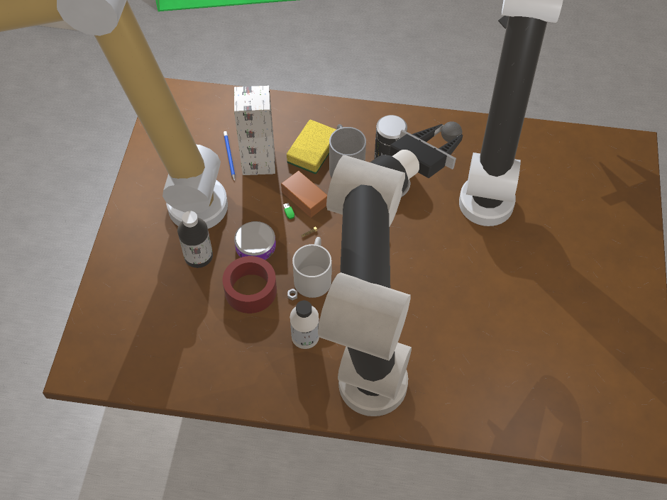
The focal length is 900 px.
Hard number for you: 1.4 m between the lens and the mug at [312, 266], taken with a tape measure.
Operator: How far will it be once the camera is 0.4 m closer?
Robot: 1 m
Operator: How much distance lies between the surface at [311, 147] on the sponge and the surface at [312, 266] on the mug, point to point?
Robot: 0.2 m
